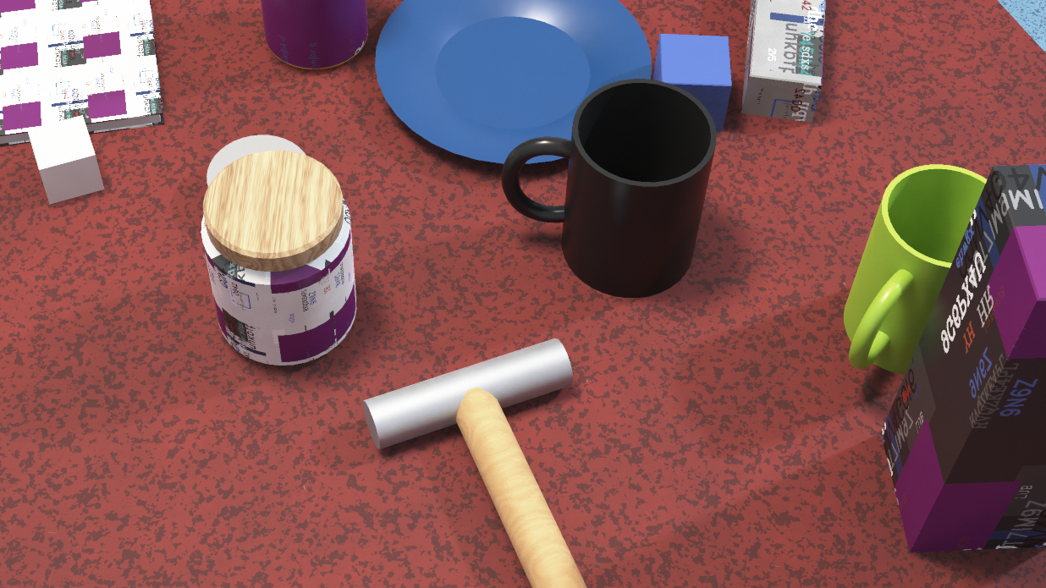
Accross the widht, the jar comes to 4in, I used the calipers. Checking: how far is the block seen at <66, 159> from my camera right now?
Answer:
49.3in.
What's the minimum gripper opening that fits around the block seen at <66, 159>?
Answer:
1.7in.
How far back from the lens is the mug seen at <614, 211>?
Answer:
45.4in.
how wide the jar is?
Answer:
4in.
